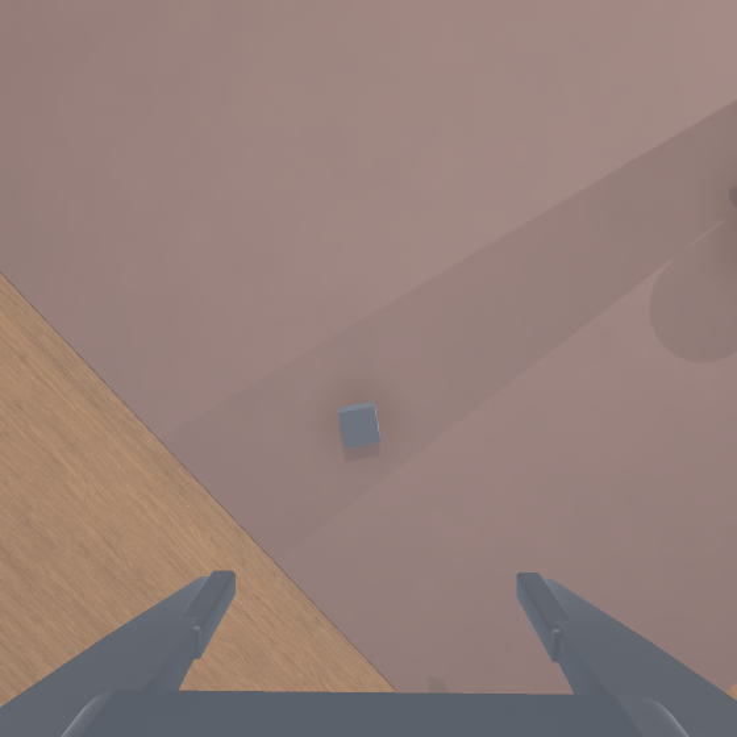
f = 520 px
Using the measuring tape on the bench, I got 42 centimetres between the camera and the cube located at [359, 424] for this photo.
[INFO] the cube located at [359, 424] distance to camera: 42 centimetres
